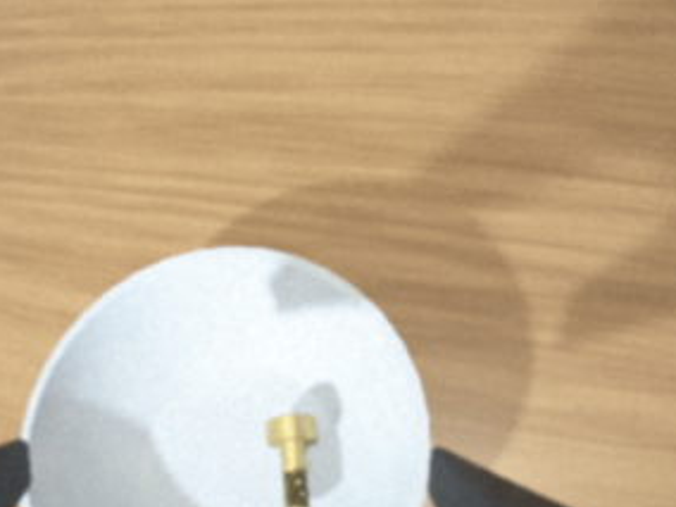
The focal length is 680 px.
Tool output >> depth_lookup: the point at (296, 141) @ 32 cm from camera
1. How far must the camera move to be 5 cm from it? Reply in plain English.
It works out to 27 cm.
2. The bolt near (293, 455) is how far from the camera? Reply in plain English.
The distance from the camera to the bolt near (293, 455) is 23.2 cm.
